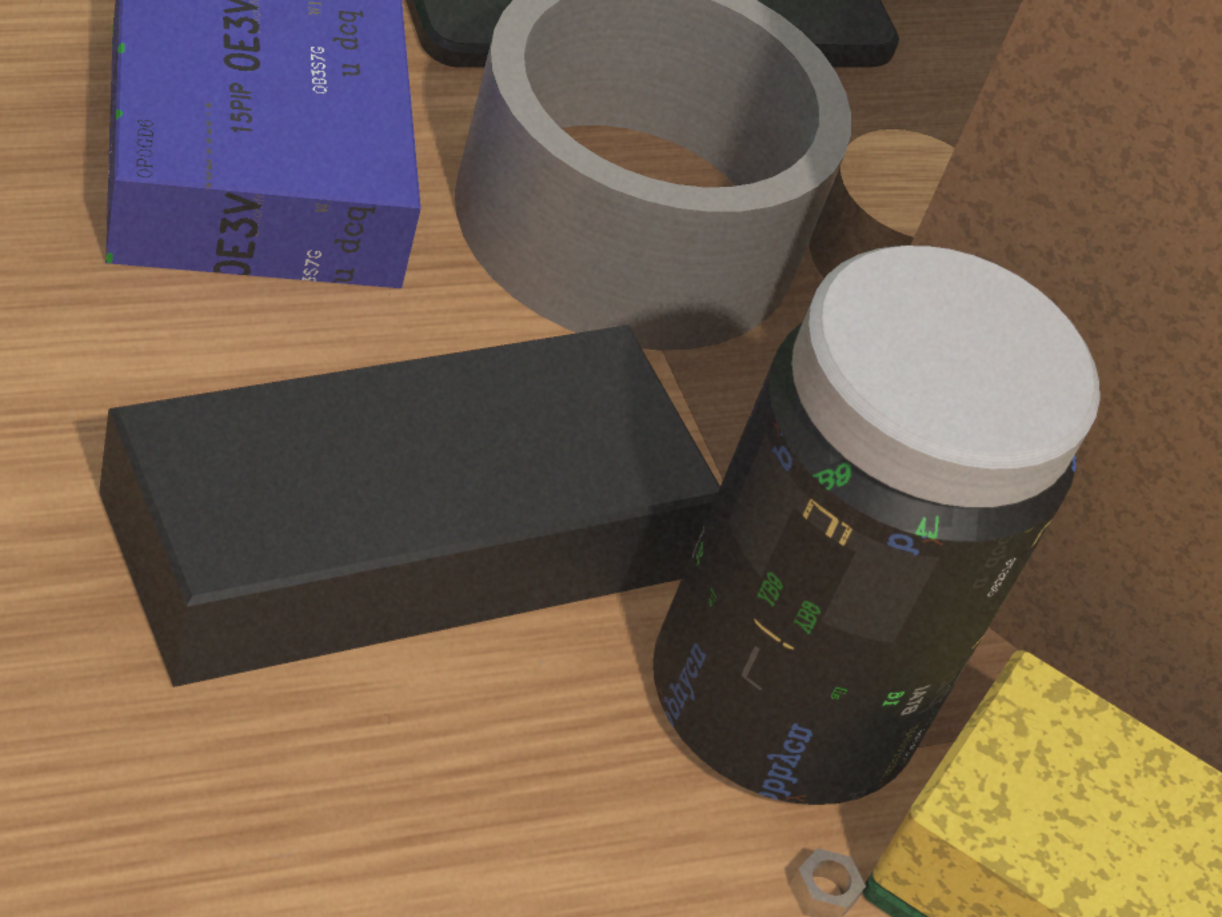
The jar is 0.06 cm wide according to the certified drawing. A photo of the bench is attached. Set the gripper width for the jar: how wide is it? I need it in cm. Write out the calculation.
0.06 cm can't be right, so I'll go by the picture.
Depth ≈ 46.7 cm
Edges: (737, 449), (1002, 601)
Size in pixels = √((1002 − 737)² + (601 − 449)²) = 305 px
Focal length ≈ 2370 px
Physical size = depth × size in pixels ÷ focal length = 46.7 × 305 ÷ 2370 = 6.0 cm
